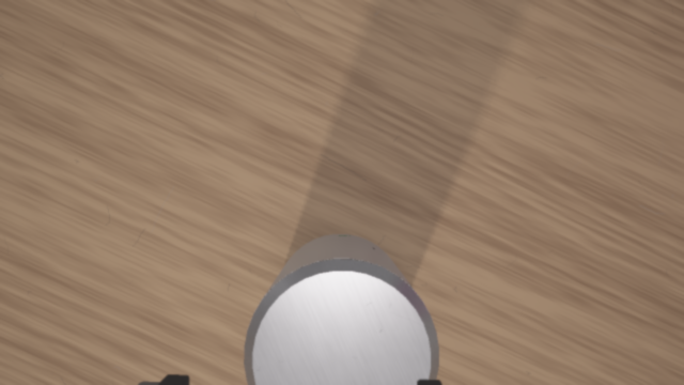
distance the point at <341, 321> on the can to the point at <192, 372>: 15 centimetres
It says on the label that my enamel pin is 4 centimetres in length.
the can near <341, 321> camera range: 18 centimetres
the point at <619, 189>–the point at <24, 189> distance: 35 centimetres
